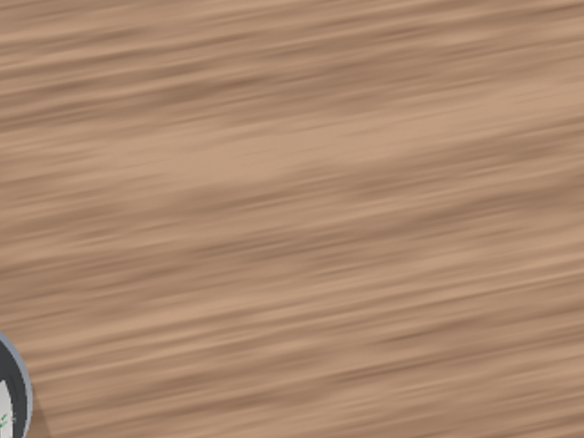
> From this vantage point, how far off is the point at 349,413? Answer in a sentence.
The z-distance from the camera to the point at 349,413 is 441 mm.
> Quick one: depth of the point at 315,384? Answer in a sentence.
In camera coordinates, the point at 315,384 has a depth of 440 mm.
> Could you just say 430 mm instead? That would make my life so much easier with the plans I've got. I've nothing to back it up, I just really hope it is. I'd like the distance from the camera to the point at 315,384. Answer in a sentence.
Along the camera's viewing axis, the point at 315,384 is 440 mm out.
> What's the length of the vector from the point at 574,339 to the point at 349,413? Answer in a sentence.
The straight-line distance between the point at 574,339 and the point at 349,413 is 89 mm.
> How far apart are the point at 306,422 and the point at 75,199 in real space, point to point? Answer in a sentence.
A string stretched from the point at 306,422 to the point at 75,199 would measure 118 mm.
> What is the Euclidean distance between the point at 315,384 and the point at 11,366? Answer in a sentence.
The direct distance between the point at 315,384 and the point at 11,366 works out to 112 mm.
